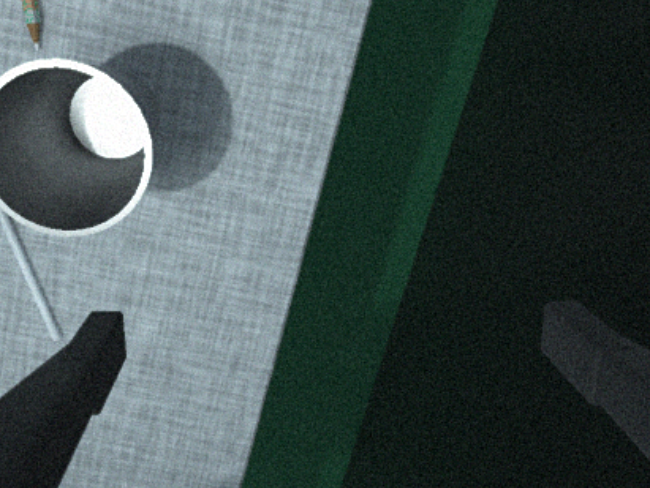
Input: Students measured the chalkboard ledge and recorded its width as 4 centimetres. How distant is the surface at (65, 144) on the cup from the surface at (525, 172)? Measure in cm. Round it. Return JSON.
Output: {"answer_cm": 64}
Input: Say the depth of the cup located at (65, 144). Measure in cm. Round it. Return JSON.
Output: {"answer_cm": 36}
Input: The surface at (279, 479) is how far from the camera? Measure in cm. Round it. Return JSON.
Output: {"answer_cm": 136}
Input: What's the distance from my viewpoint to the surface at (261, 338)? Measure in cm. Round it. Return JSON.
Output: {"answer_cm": 44}
